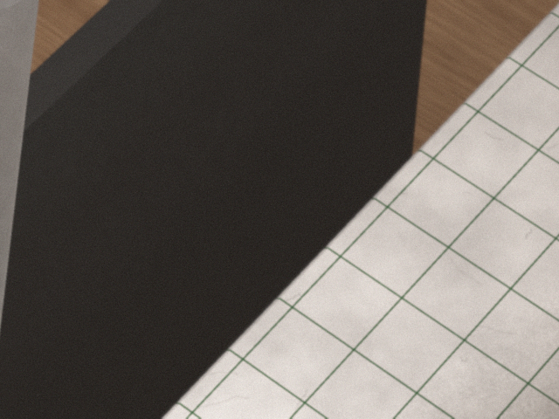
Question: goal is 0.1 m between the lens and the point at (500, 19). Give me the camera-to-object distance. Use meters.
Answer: roughly 2.63 m

